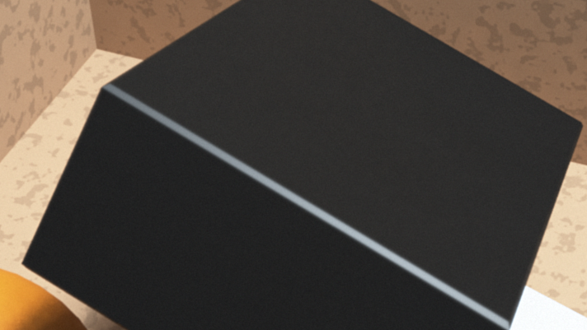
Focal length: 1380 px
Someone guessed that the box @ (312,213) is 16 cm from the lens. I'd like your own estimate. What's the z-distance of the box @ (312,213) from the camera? 20.7 cm
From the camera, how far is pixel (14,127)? 38.8 cm
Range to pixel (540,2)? 34.8 cm
